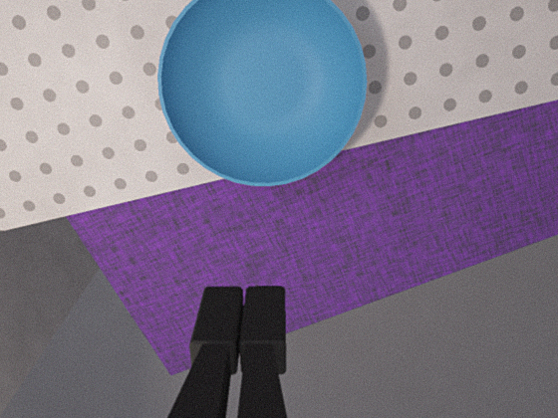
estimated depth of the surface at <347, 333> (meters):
1.65
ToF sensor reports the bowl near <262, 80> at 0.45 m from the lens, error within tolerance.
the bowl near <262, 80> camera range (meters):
0.45
